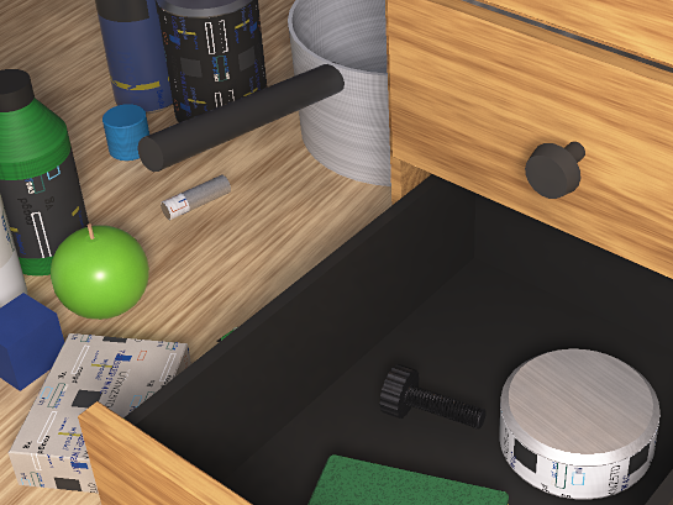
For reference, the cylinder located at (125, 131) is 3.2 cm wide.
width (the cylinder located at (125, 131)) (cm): 3.2
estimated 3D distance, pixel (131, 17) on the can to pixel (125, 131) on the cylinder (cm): 8.7
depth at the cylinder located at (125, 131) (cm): 91.5
